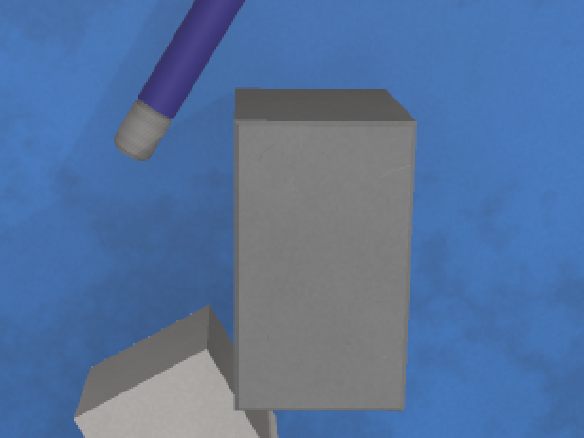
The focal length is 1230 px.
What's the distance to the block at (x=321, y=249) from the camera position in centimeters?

Maybe 20 cm.

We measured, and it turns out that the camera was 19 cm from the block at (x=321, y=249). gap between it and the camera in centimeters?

From what you told me, 19 cm.

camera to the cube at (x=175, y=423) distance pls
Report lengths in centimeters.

21 cm.

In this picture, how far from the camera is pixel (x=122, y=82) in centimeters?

That's 23 cm.

